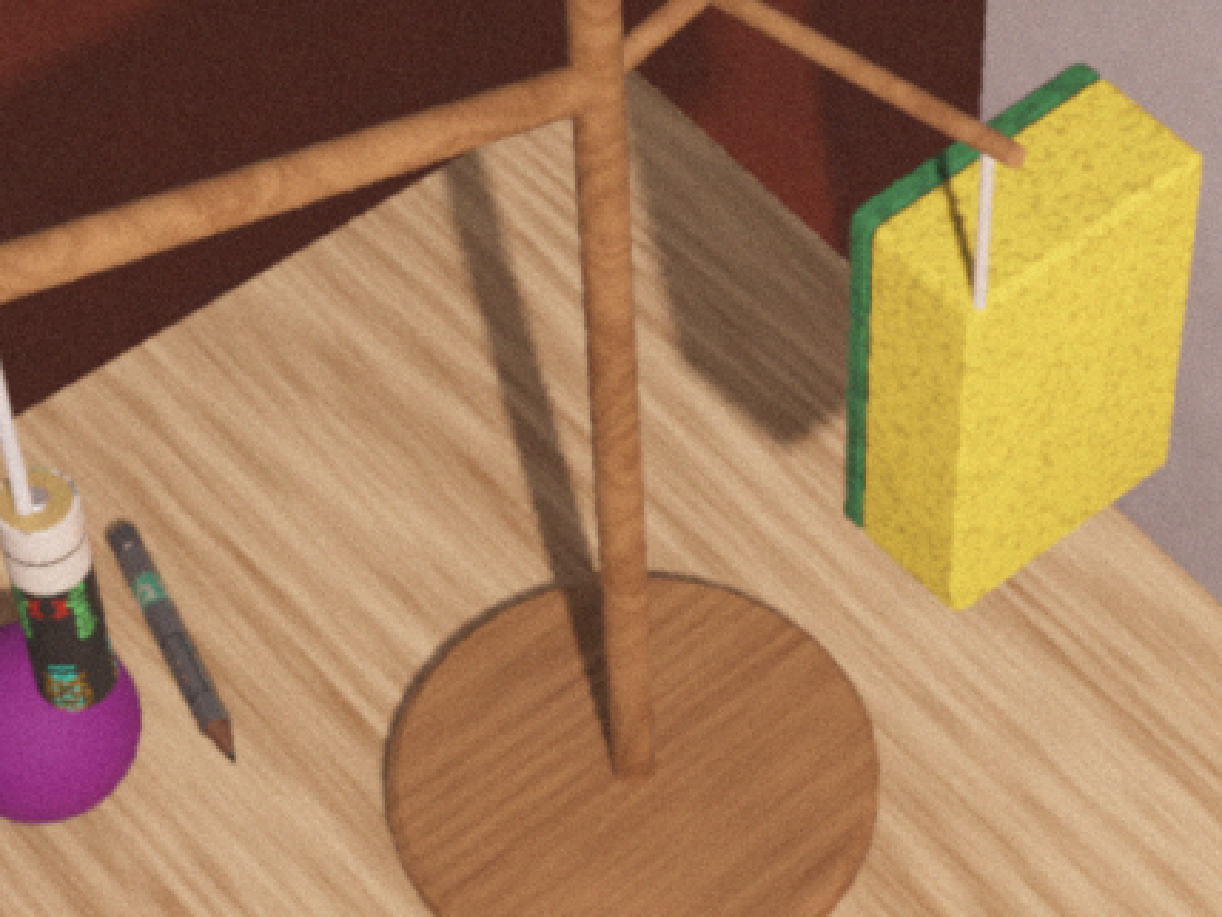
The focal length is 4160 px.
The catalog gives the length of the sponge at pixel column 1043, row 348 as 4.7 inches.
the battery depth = 34.8 inches.
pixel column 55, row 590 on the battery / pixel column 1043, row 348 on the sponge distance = 8.5 inches.
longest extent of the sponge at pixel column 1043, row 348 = 4.7 inches.
